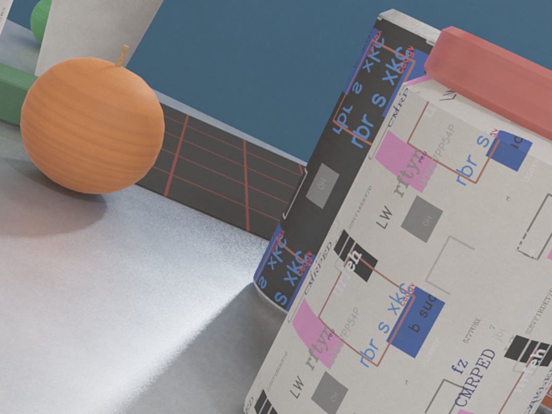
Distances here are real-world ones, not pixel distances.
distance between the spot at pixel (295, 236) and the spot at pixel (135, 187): 11.8 cm.
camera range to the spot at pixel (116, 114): 37.6 cm.
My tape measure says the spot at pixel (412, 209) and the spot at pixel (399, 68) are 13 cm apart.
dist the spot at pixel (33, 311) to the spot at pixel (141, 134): 12.4 cm.
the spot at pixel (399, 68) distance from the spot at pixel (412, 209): 13 cm.
